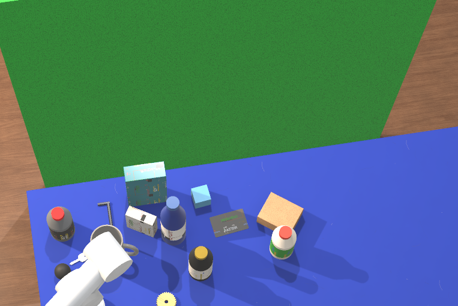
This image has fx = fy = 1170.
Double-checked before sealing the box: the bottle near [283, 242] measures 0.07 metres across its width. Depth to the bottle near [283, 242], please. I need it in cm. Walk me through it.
Real size: about 7.0 cm (from the question)
Endpoints: (271, 239), (294, 245)
Apparent size = sqrt((294 - 271)^2 + (245 - 239)^2) = 24 px
Depth = focal length * real size / apparent size = 1170 * 7.0 / 24 = 341.2 cm
